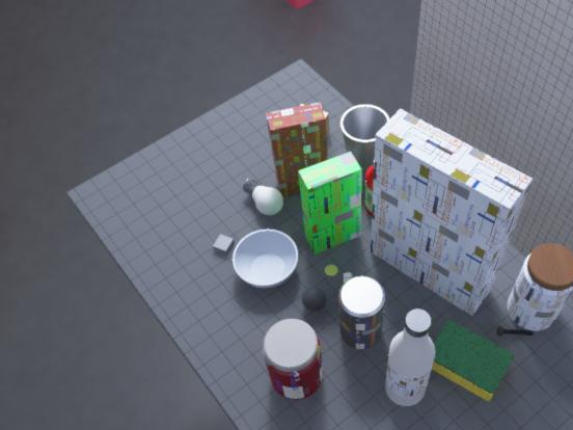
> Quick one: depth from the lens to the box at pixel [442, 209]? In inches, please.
34.4 inches.
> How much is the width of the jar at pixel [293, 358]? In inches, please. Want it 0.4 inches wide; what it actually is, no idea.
2.9 inches.
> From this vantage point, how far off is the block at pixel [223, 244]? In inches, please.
43.4 inches.
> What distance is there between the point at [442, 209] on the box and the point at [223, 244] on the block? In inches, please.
15.9 inches.
